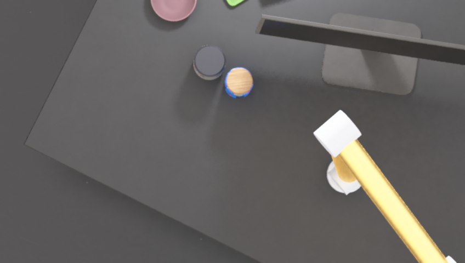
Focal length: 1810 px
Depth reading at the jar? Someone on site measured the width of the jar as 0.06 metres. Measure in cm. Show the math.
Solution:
True size = 6.0 cm (given)
Opposite edges: (224, 82), (253, 82)
Size in the image = 253 − 224 = 29 px
Distance from the camera = focal length × true size ÷ size in the image = 1810 × 6.0 ÷ 29 = 374.5 cm
